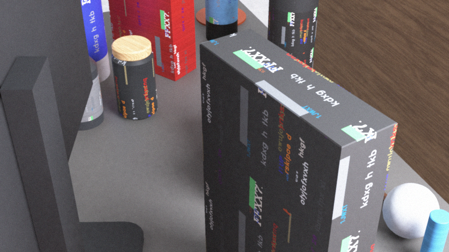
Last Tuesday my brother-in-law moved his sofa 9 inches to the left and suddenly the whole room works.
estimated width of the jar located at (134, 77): 2.4 inches
